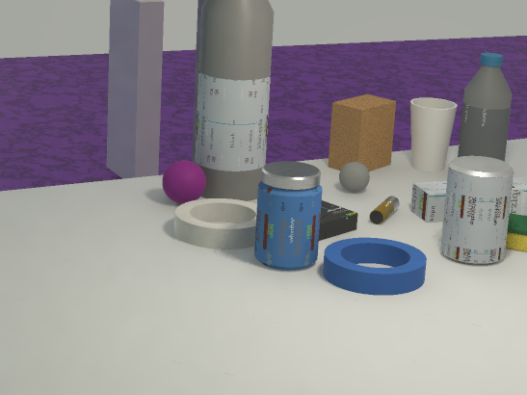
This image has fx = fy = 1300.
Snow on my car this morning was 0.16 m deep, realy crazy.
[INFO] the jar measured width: 0.07 m
